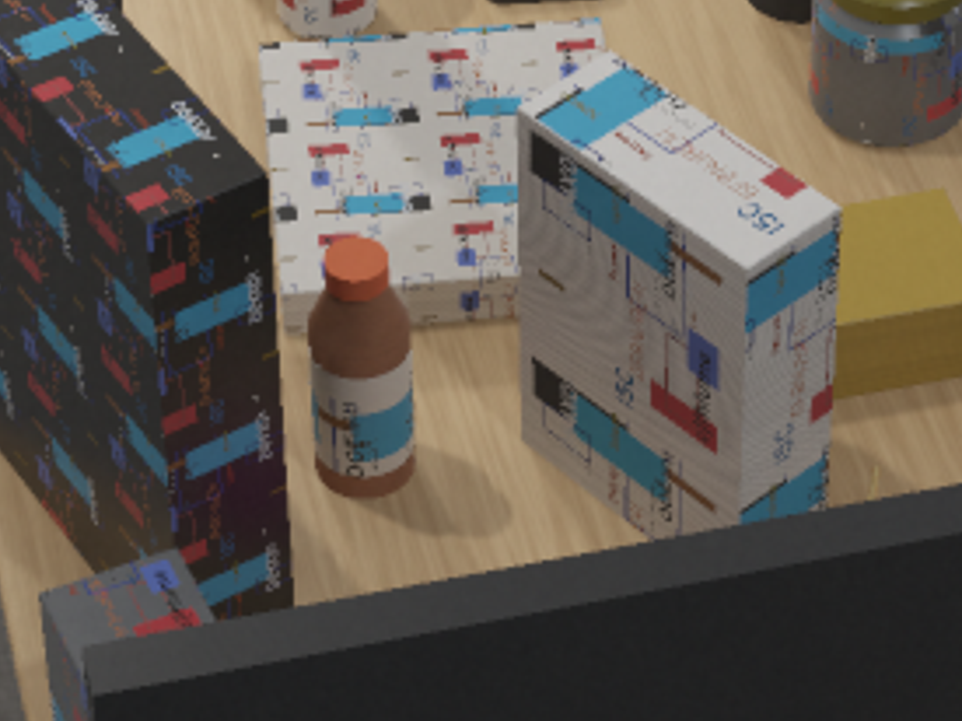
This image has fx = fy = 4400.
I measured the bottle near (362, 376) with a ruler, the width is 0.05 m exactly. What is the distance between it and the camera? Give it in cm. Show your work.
Real size ≈ 5.0 cm (your figure)
Edges: (313, 370), (411, 367)
Size in pixels = sqrt((411 - 313)^2 + (370 - 367)^2) = 98 px
Depth = focal length * real size / size in pixels = 4400 * 5.0 / 98 = 224.5 cm
